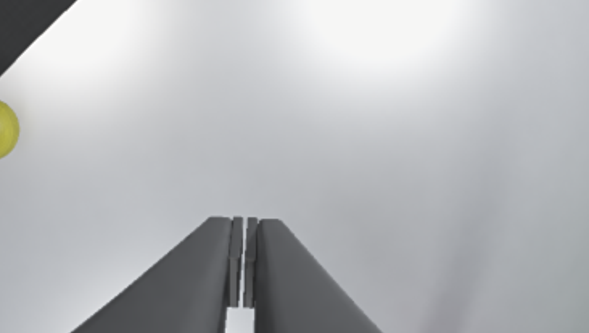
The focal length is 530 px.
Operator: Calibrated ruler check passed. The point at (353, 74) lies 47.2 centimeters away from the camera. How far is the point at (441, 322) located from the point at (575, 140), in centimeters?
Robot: 25.4 centimeters
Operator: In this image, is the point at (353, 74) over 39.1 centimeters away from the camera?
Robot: yes
